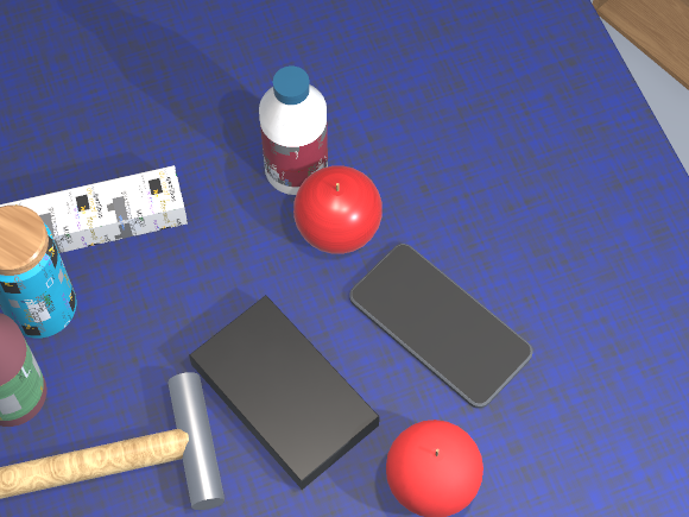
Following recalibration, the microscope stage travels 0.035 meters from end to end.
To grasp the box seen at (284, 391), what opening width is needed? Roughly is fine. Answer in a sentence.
It's about 0.09 meters across.
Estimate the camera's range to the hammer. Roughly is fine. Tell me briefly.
1.19 meters or so.
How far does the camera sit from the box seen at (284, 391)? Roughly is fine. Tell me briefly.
Somewhere near 1.21 meters.
